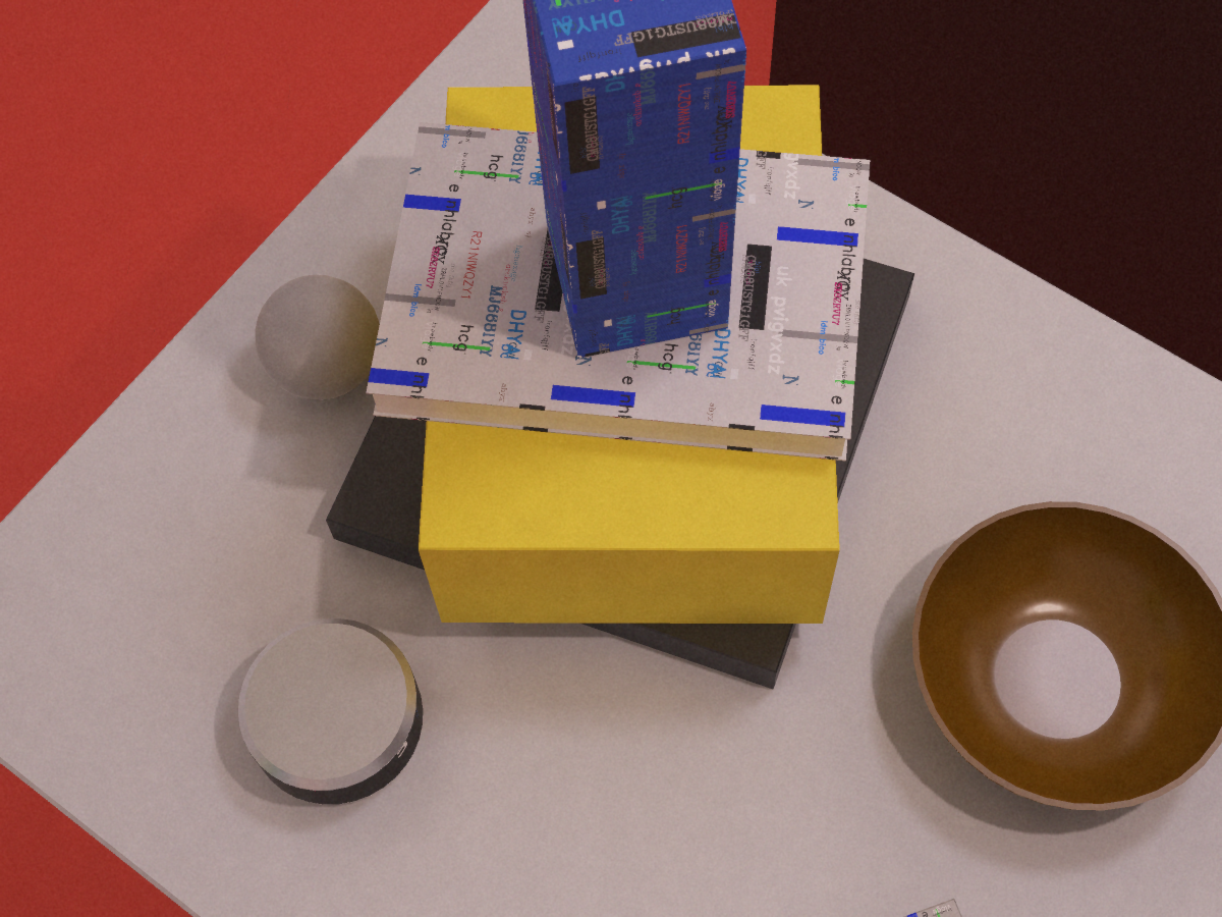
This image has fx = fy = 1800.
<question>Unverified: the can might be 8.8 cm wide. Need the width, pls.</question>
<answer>8.3 cm.</answer>
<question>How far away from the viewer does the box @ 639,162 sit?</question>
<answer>67.7 cm.</answer>
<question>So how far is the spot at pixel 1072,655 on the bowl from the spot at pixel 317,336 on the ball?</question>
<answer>40.8 cm.</answer>
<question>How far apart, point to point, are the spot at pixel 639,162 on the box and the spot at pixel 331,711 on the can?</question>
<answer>32.2 cm.</answer>
